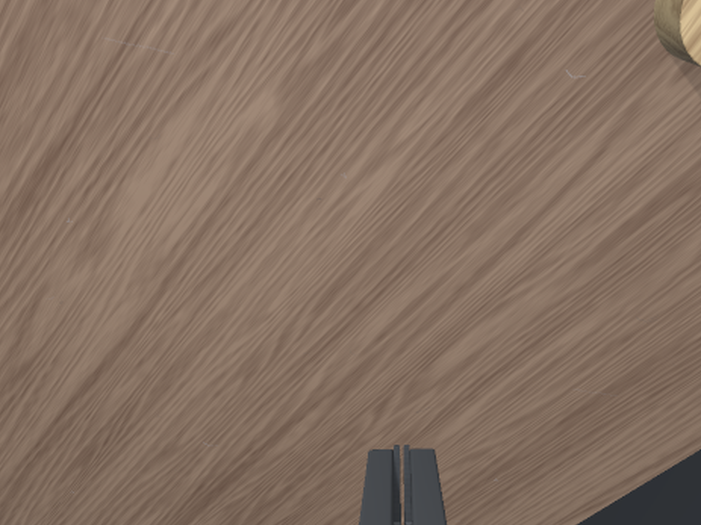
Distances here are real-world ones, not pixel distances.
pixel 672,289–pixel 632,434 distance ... 10cm.
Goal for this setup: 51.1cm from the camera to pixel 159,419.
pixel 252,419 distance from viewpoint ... 30cm.
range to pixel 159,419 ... 30.4cm.
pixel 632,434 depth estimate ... 29cm.
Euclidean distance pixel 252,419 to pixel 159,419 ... 5.1cm.
